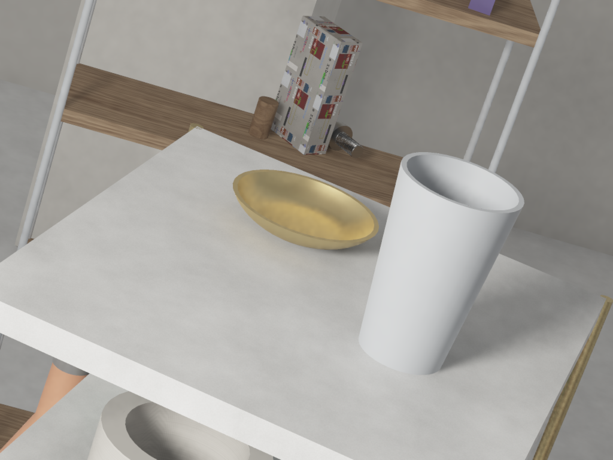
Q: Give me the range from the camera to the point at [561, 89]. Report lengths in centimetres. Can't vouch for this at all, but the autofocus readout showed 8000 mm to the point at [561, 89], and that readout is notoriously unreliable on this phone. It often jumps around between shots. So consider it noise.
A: Roughly 477.3 cm
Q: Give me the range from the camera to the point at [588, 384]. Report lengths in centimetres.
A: Roughly 421.4 cm
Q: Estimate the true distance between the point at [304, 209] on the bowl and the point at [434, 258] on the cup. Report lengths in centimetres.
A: Roughly 19.8 cm
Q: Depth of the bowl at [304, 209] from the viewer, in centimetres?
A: Roughly 119 cm
